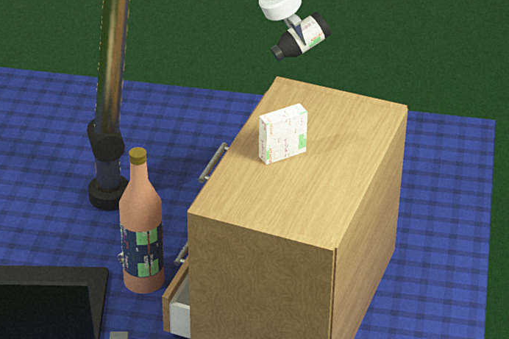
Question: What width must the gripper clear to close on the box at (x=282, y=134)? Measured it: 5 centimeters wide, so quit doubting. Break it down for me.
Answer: Real size = 5.0 cm (your figure)
No estimate is needed, so the answer is 5.0 cm.
